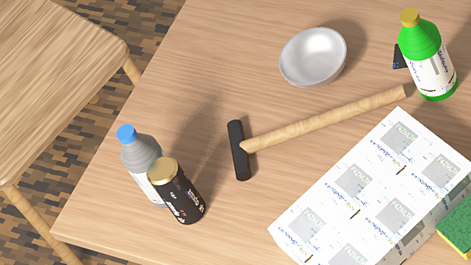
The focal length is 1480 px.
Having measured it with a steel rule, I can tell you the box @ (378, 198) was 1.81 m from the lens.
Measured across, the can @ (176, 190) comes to 0.04 m.
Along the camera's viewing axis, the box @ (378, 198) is 1.81 m out.
